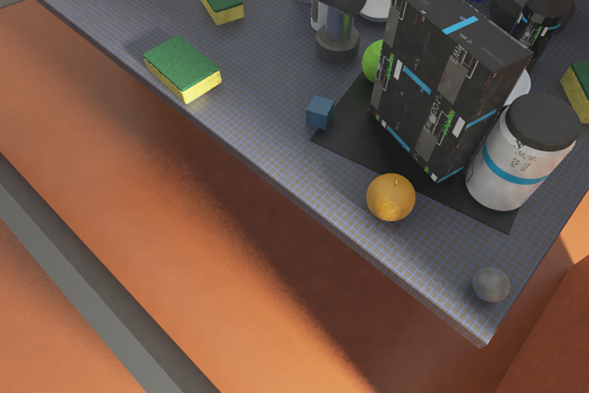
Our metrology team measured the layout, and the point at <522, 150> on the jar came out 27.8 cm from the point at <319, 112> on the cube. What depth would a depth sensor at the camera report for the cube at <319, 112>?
63.4 cm.
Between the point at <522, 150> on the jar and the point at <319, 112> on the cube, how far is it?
The stated value is 27.8 cm.
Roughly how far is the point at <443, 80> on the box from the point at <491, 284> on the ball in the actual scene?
24.3 cm
